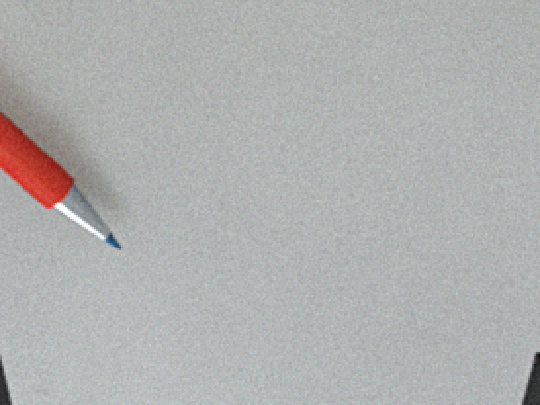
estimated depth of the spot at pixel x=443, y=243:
8.2 in.
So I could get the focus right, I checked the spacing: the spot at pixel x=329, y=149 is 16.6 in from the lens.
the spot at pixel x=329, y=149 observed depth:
16.6 in.
